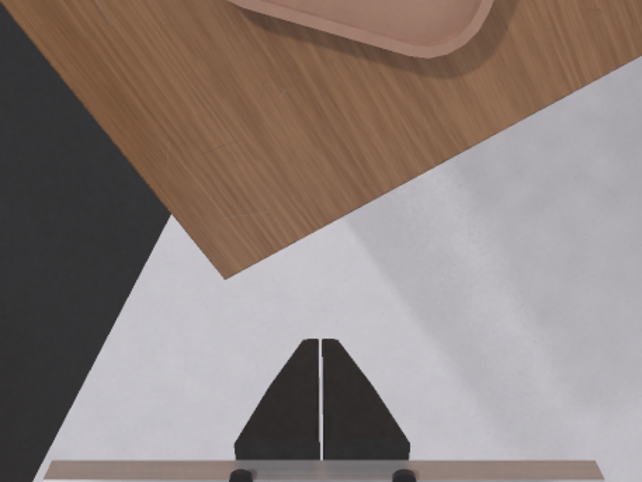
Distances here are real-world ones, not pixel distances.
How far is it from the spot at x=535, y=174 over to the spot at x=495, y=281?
293 mm
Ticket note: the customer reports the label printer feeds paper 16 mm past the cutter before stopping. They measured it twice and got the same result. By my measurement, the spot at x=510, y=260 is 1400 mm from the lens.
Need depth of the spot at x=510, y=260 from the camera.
1400 mm
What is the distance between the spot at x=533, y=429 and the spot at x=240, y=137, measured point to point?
1626 mm
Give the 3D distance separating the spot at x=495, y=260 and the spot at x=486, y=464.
1336 mm
